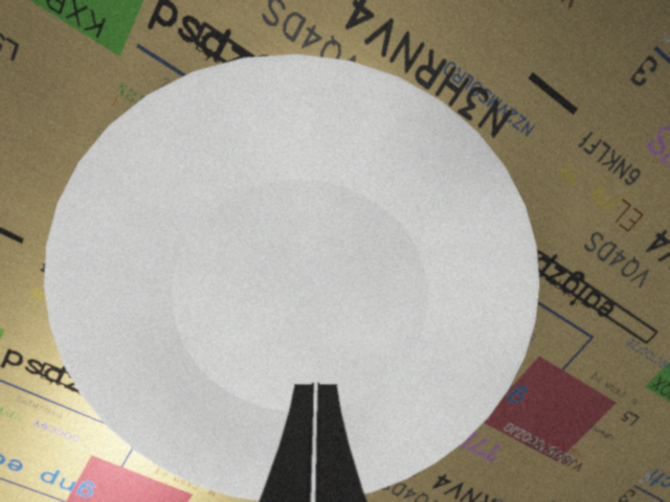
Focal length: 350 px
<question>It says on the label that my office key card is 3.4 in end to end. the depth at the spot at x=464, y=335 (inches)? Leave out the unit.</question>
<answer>8.6</answer>
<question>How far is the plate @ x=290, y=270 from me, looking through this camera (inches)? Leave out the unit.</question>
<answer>8.2</answer>
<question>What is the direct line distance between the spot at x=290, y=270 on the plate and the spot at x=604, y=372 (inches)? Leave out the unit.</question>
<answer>9</answer>
